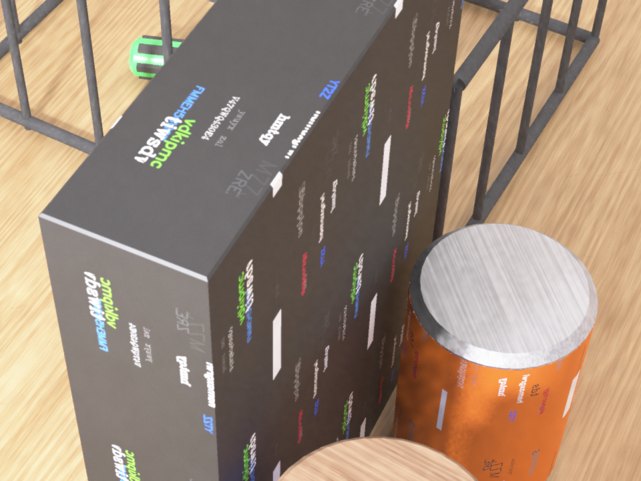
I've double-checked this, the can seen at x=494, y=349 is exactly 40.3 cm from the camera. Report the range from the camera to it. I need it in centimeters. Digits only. 40.3
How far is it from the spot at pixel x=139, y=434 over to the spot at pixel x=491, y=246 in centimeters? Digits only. 14.6
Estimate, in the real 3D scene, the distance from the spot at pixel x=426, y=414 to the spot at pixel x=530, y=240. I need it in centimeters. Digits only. 6.3
